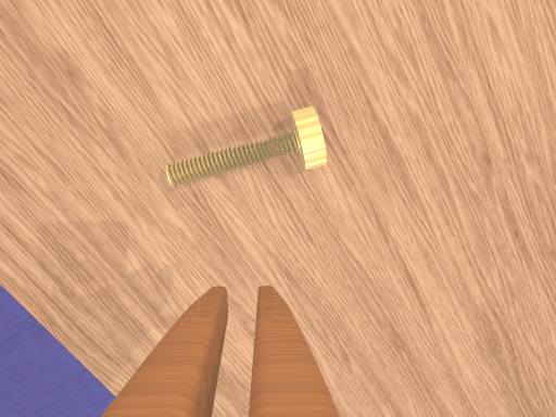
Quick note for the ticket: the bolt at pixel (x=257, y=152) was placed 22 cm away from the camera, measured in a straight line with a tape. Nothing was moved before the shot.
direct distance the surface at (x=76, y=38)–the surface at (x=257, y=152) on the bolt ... 13 cm
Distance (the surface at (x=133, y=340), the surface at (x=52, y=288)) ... 8 cm
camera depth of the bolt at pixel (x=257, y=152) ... 22 cm
